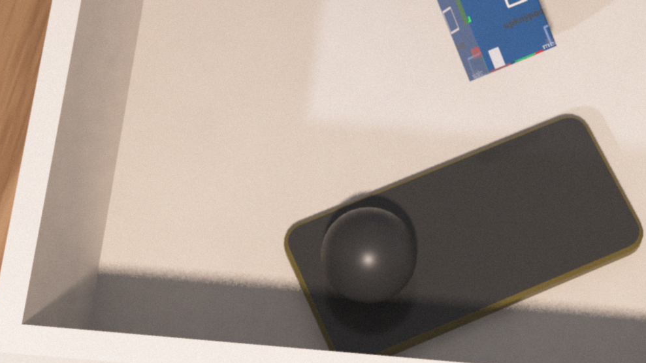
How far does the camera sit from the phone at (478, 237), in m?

around 0.805 metres

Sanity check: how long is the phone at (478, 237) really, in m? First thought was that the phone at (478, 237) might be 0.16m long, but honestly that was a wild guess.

around 0.156 metres

